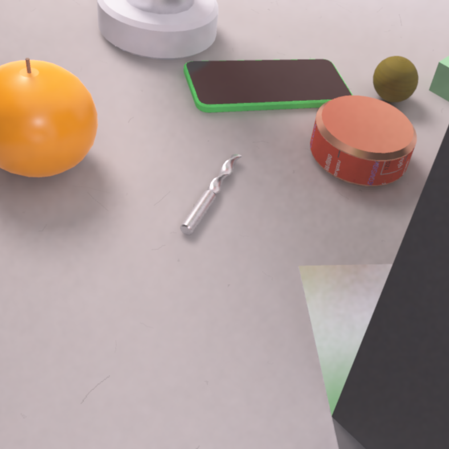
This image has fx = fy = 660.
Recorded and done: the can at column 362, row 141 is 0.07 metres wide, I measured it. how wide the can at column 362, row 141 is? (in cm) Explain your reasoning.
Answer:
True size ≈ 7.0 cm, as given
Answer: 7.0 cm
